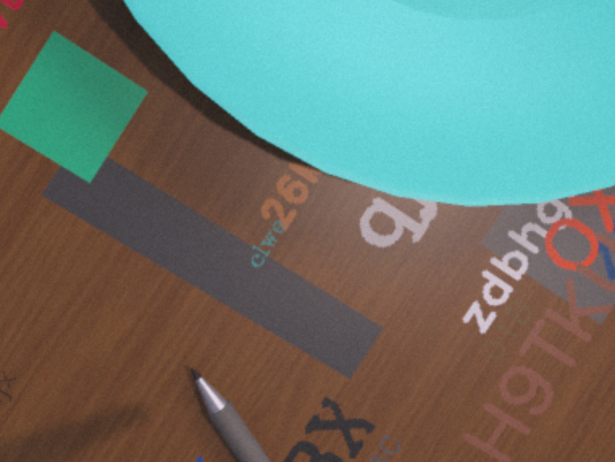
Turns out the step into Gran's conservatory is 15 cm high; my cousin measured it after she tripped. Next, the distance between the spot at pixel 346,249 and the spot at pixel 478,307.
4.7 cm.
